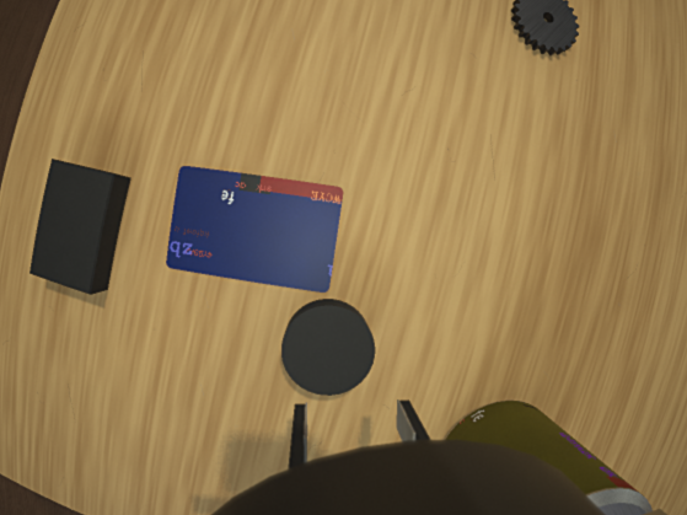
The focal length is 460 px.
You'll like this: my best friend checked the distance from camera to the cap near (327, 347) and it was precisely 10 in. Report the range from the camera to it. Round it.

The cap near (327, 347) is at a depth of 10 in.

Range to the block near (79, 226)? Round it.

Seen from the camera, the block near (79, 226) lies at a depth of 10 in.

